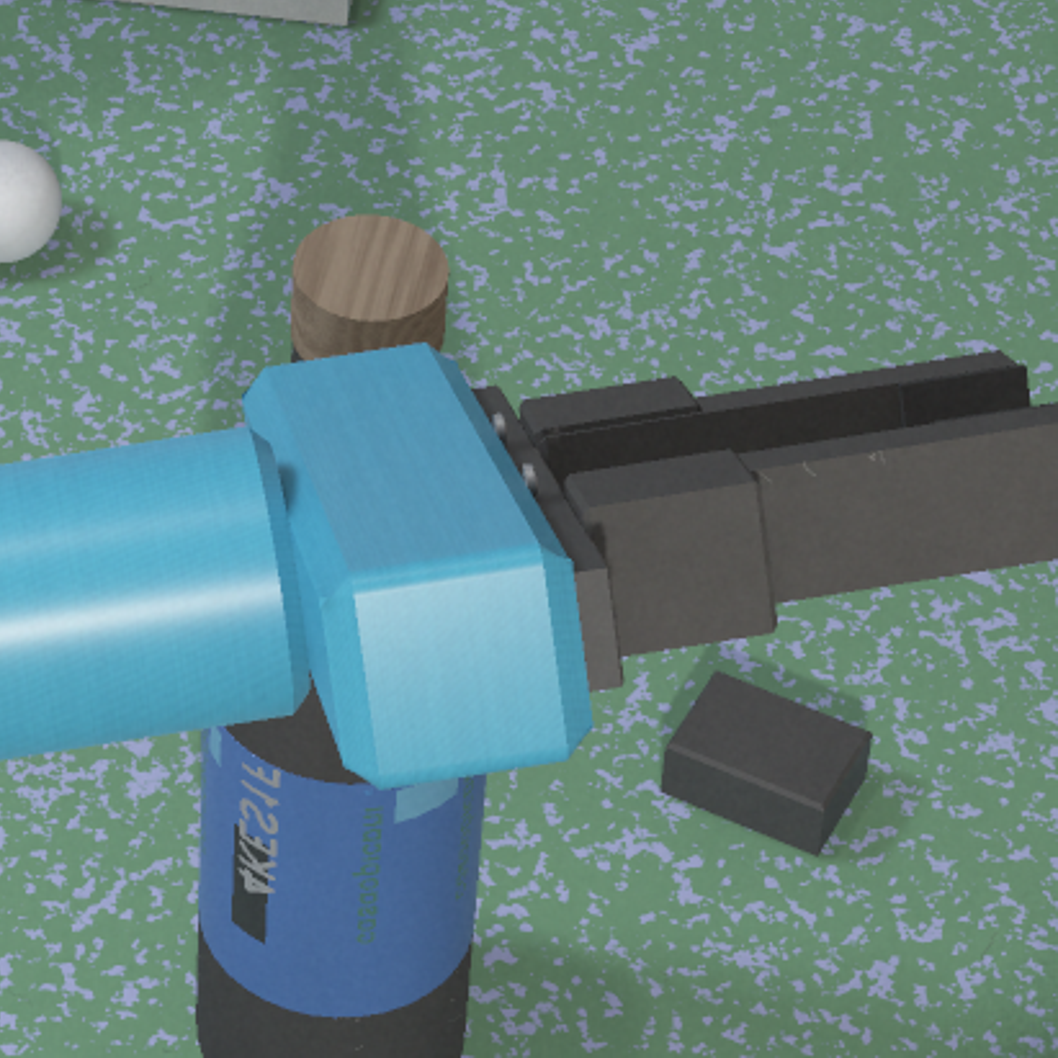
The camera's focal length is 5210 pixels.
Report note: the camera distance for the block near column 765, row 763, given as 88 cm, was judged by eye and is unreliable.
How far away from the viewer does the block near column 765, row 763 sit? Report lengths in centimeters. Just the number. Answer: 119.4
